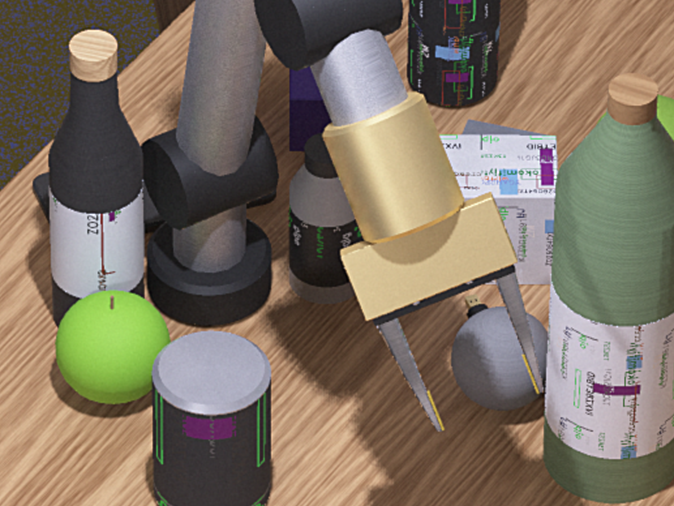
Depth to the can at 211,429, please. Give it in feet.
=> 12.5
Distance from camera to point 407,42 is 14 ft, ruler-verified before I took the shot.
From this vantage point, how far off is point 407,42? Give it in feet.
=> 14
